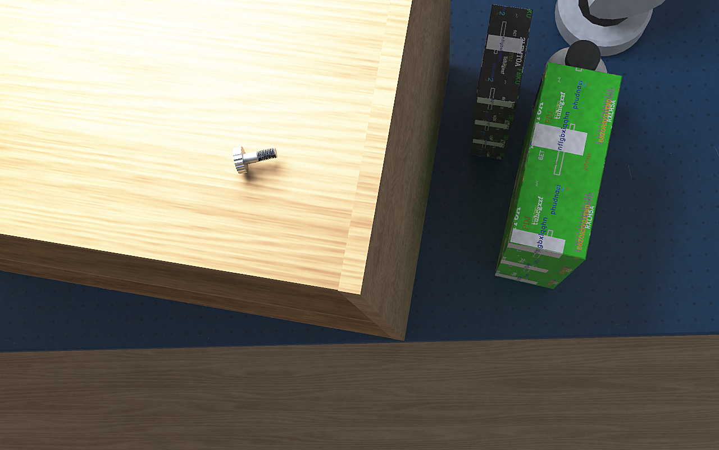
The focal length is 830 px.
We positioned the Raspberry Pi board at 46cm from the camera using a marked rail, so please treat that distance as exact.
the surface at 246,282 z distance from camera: 67cm
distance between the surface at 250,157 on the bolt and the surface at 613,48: 58cm
